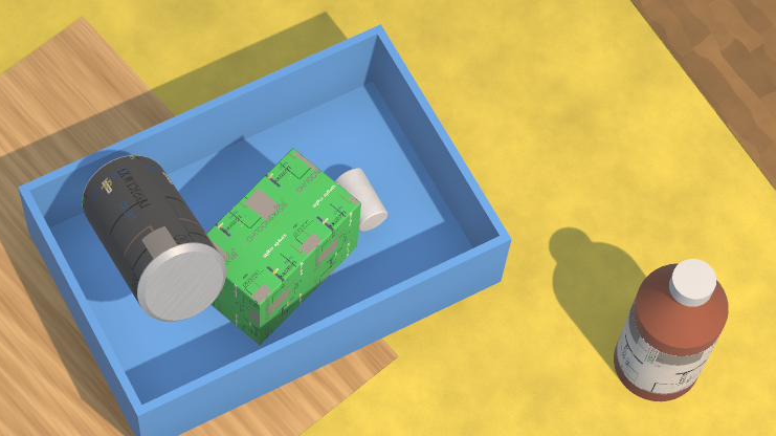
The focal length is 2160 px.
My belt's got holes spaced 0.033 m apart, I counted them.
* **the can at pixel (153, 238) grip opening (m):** 0.07
